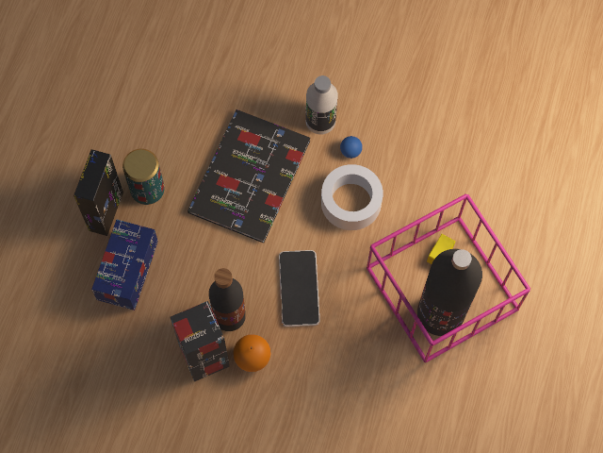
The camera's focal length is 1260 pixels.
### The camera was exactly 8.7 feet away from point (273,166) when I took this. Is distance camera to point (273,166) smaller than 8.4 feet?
no

